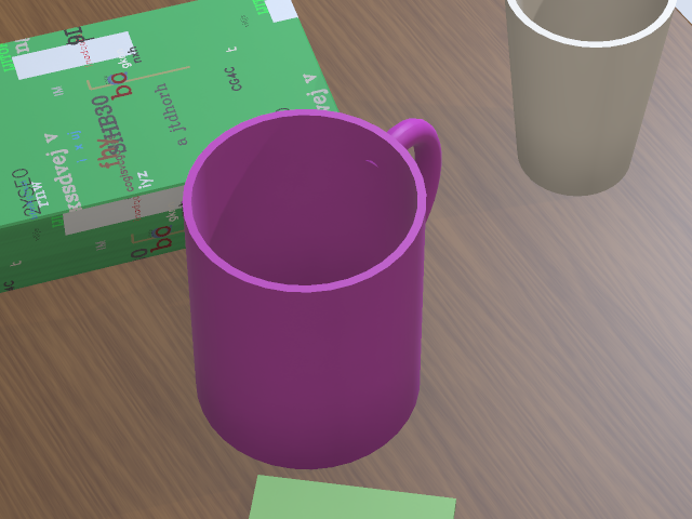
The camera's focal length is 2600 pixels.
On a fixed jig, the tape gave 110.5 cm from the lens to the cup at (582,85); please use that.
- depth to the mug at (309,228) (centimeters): 109.9
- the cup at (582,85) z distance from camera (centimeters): 110.5
